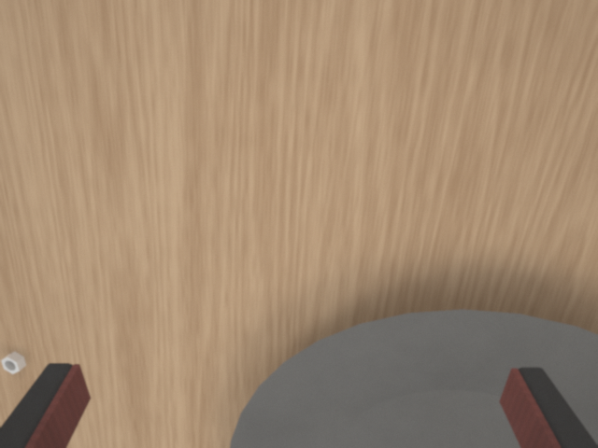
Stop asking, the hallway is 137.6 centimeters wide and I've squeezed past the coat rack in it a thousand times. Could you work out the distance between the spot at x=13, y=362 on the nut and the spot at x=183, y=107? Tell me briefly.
17 centimeters
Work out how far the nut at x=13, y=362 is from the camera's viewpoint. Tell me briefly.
Maybe 23 centimeters.
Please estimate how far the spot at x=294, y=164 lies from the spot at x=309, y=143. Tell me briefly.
They're about 1 centimeter apart.
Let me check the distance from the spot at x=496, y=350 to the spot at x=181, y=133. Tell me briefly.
Close to 14.6 centimeters.
